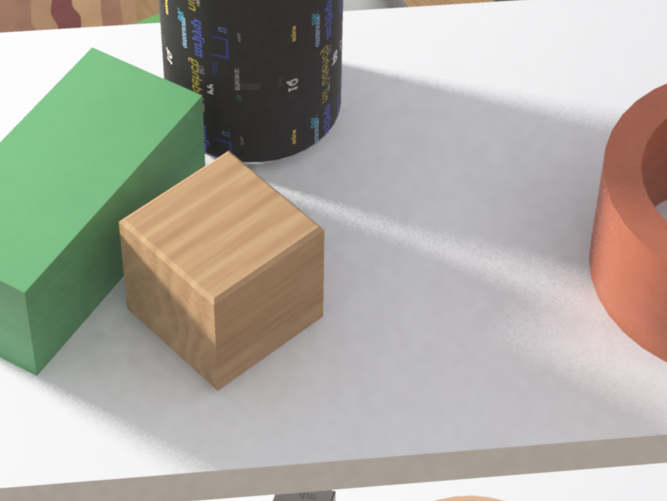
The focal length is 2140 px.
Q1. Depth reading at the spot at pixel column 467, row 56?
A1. I'd estimate 0.831 metres.

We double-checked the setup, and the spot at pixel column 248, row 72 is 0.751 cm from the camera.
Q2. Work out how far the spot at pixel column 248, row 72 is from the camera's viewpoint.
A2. About 0.751 metres, going by the photo. Is 0.751 cm a typo?

